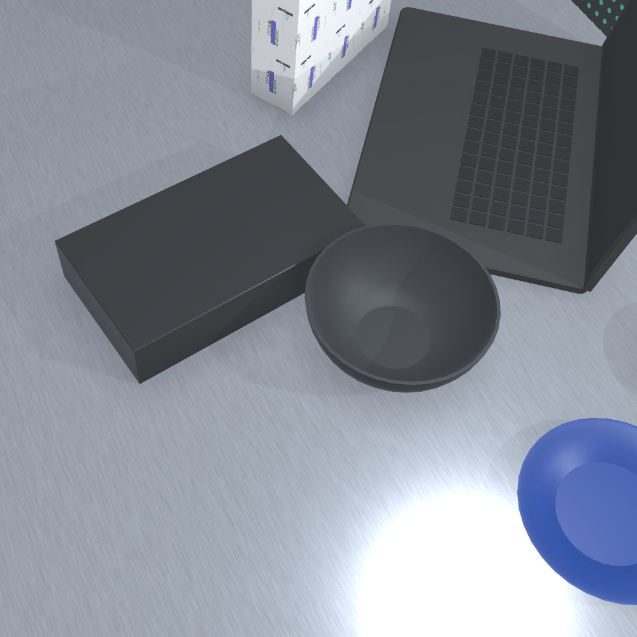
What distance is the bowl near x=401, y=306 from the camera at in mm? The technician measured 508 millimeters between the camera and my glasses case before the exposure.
Looks like 849 millimeters.
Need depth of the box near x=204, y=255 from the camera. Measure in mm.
It's 804 millimeters away.
